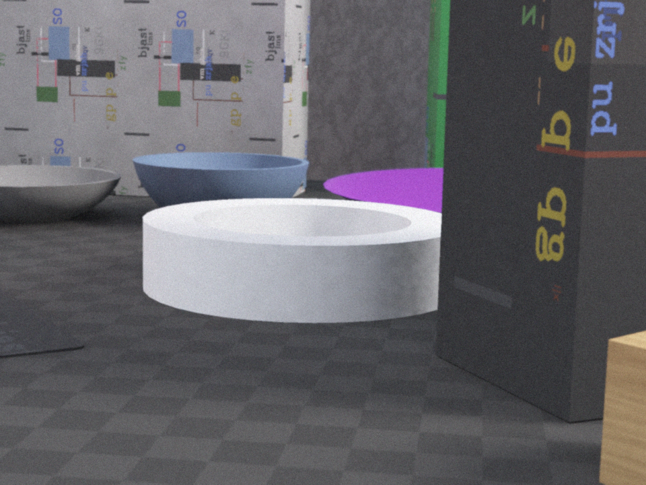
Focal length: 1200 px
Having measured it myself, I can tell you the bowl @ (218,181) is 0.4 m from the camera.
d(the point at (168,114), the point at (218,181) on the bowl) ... 0.095 m.
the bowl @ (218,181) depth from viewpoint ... 0.4 m.
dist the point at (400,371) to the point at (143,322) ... 0.068 m.
